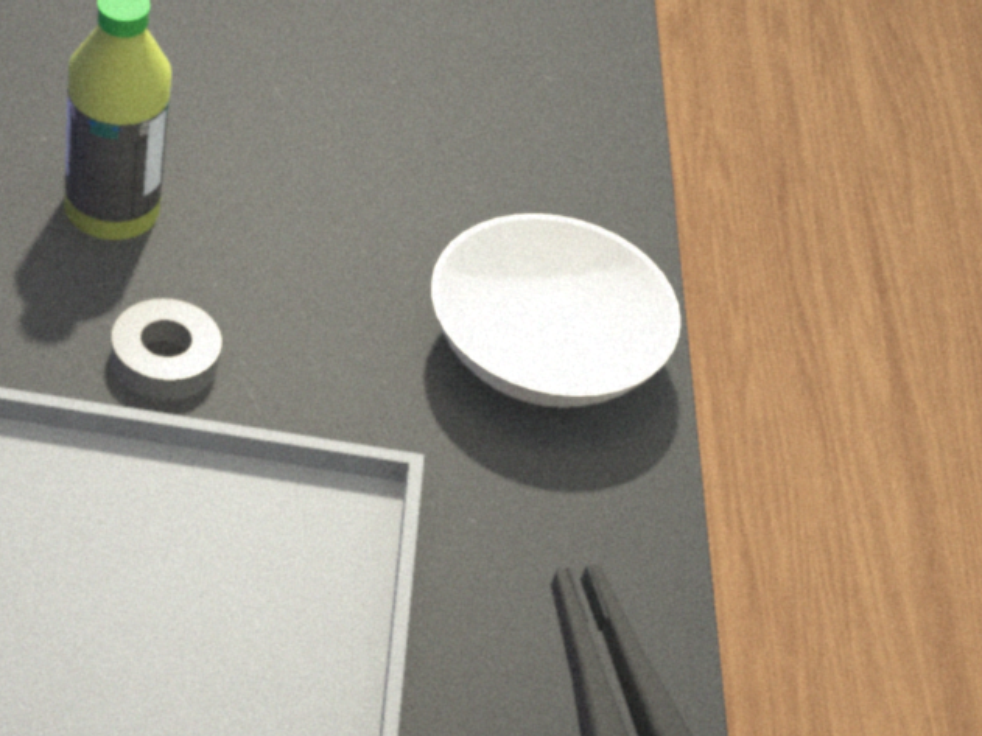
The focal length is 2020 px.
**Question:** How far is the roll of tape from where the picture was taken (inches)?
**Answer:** 47.2 inches.

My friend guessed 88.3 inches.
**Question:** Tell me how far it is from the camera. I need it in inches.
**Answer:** 47.2 inches.

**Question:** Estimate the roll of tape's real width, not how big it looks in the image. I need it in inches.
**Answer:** 2.5 inches.

